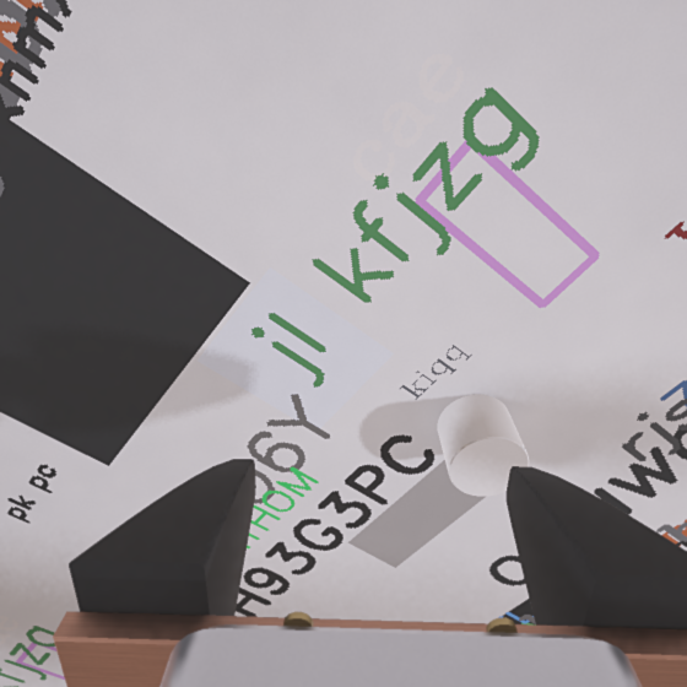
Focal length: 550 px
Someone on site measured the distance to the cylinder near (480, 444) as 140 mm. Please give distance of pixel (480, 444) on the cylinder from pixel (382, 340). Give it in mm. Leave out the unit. 37
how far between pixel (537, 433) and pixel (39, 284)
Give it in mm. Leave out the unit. 142
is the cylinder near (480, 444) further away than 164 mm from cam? No
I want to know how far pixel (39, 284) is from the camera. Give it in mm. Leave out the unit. 136
